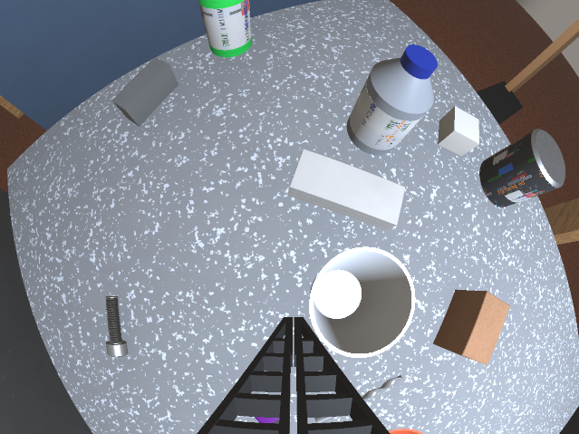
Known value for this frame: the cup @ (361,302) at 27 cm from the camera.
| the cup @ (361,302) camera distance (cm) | 27 |
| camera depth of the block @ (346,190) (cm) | 26.7 |
